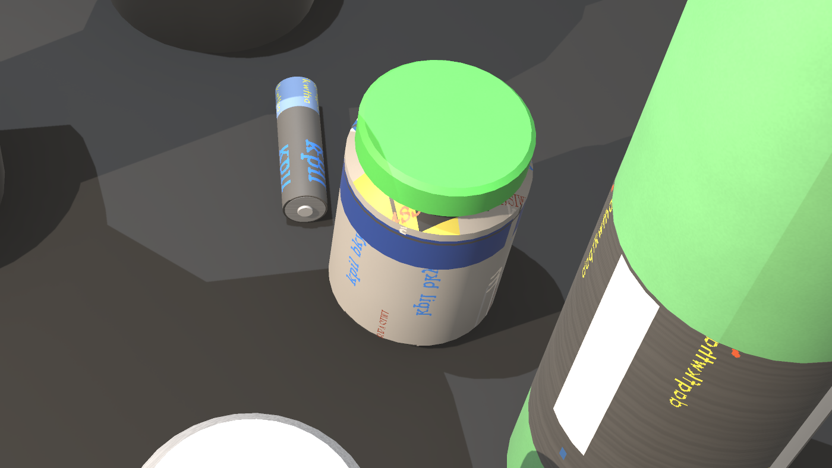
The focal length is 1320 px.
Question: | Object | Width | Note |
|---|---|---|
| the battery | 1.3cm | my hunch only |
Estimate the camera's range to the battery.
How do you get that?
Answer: Physical span ≈ 1.8 cm
Endpoints: (278, 150), (322, 148)
Span in the image = √((322 - 278)² + (150 - 148)²) = 44 px
Distance = focal length · physical span / span in the image = 1320 · 1.8 / 44 = 54.0 cm
